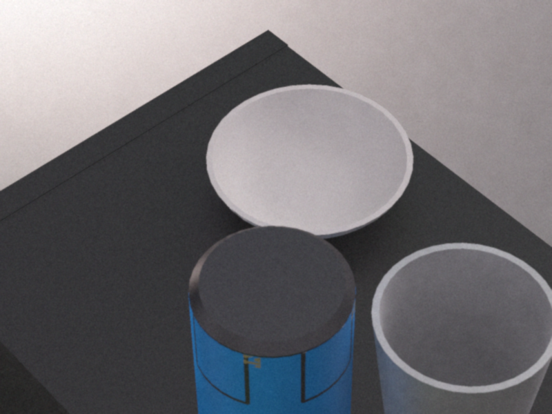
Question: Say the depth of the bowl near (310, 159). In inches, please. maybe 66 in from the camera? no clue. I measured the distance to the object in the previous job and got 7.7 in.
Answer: Roughly 32.7 in.

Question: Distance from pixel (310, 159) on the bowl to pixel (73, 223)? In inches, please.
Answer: Roughly 5 in.

